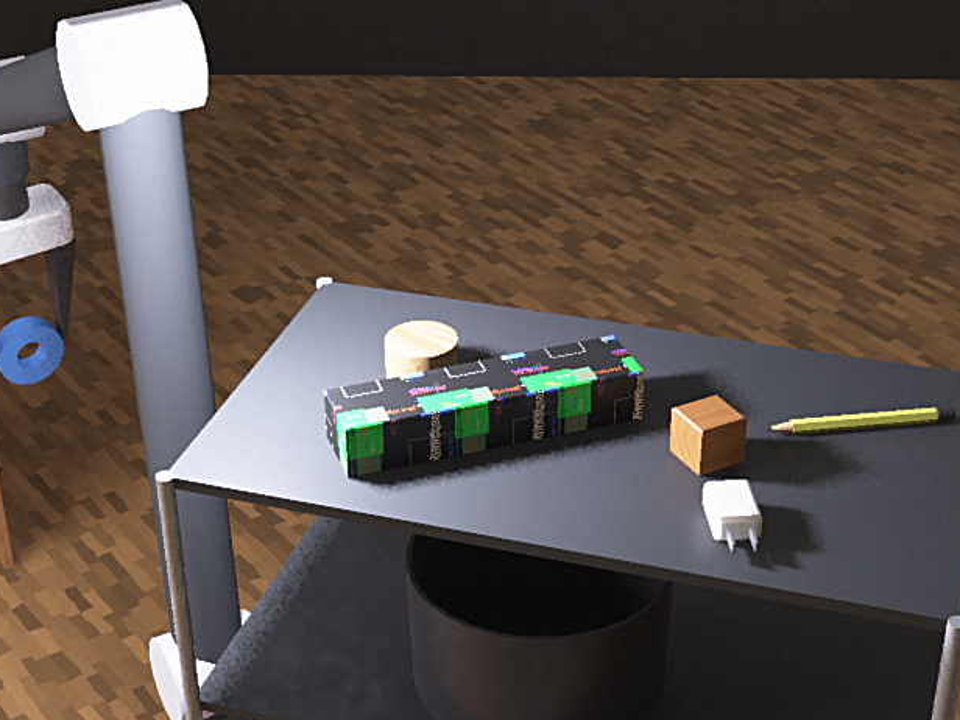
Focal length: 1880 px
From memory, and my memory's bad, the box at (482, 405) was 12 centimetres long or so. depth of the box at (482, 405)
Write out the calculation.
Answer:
Real span ≈ 19.6 cm
Endpoints: (328, 435), (643, 372)
Apparent span = √((643 - 328)² + (435 - 372)²) = 321 px
Distance from the camera = focal length × real span / apparent span = 1880 × 19.6 / 321 = 114.8 cm
